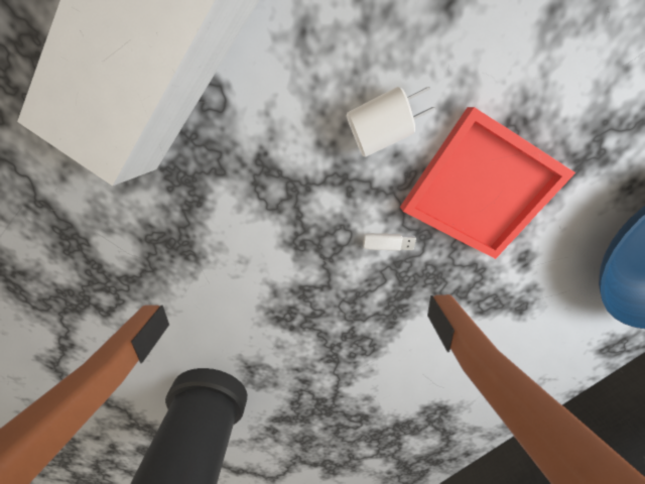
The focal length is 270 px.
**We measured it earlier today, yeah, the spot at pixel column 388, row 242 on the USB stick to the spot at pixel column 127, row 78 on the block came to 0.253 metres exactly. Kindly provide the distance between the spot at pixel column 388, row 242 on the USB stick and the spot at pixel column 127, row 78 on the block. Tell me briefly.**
0.253 metres, as you mentioned.

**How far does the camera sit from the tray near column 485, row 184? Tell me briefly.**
It's 0.268 metres away.

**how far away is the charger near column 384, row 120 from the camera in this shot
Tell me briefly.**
Depth: 0.219 metres.

